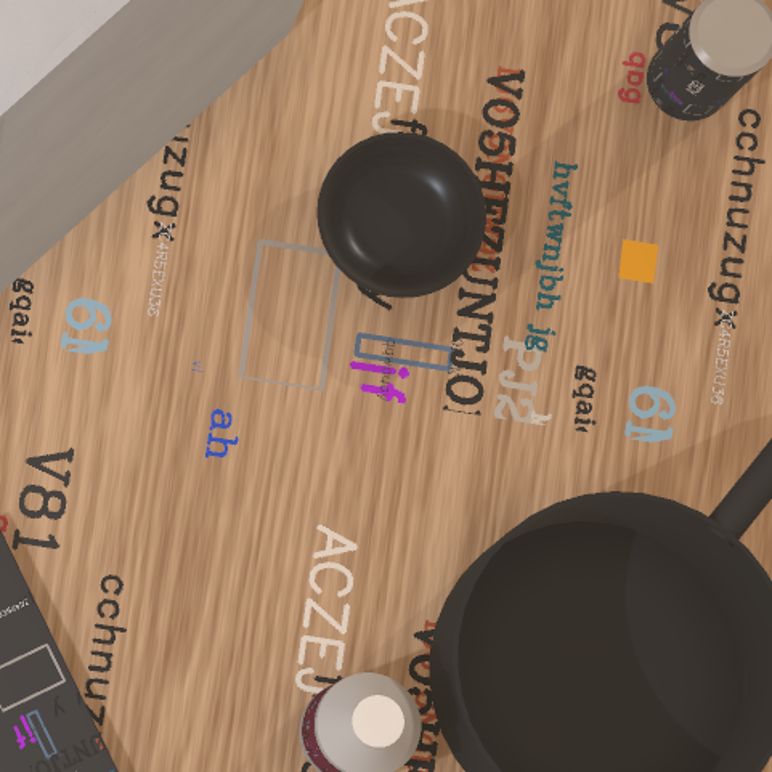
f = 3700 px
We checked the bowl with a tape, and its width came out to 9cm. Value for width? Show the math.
Physical size ≈ 9.0 cm, as given
There's nothing to calculate: the width is 9.0 cm.
